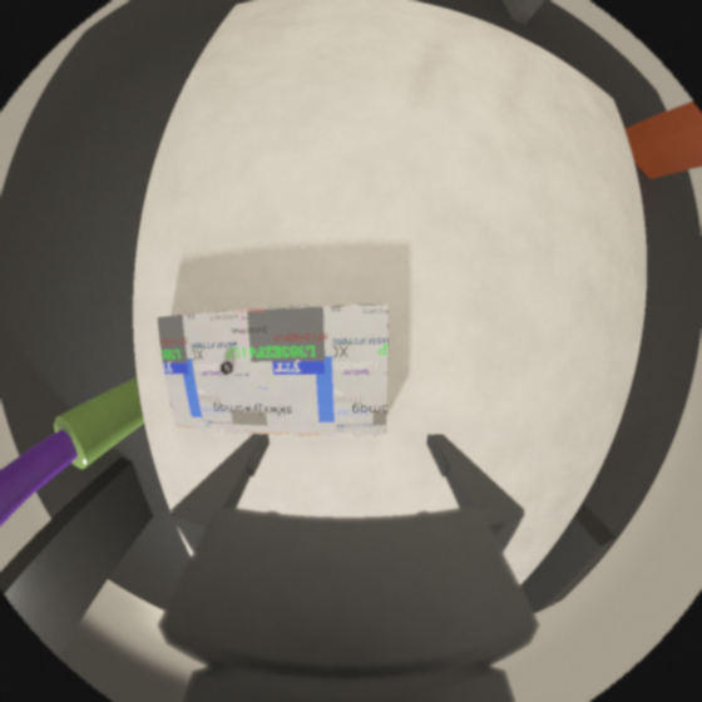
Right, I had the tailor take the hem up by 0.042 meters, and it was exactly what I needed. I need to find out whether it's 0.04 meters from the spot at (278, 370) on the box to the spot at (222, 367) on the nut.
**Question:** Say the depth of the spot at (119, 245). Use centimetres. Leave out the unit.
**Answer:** 91.6

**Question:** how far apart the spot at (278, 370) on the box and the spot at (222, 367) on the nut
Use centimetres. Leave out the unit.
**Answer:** 4.6

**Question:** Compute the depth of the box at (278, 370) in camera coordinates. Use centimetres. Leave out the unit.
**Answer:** 19.4

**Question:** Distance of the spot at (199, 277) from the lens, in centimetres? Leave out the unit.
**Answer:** 19.9

